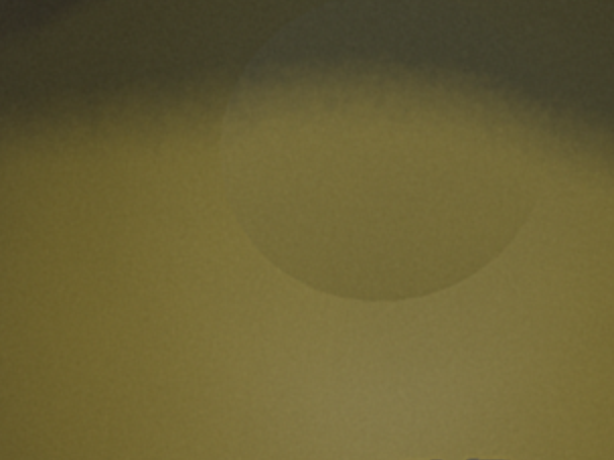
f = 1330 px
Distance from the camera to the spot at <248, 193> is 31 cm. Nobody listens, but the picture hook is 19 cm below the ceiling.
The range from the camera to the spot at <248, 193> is 31 cm.
